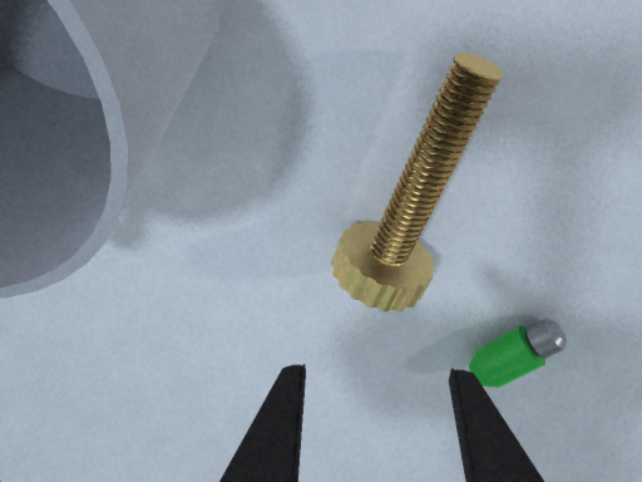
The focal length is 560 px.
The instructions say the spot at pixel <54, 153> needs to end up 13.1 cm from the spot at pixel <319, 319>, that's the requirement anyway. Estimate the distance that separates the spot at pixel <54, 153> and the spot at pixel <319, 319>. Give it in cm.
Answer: Approximately 14.3 cm.
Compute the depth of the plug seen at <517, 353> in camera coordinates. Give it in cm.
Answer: Around 25.4 cm.
